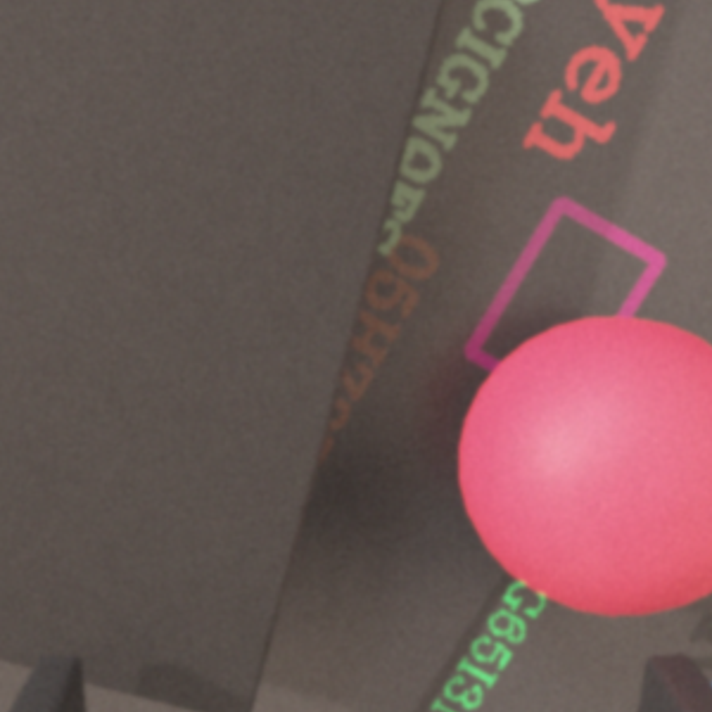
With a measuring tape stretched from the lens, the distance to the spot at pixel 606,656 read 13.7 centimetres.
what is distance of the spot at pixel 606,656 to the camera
13.7 centimetres
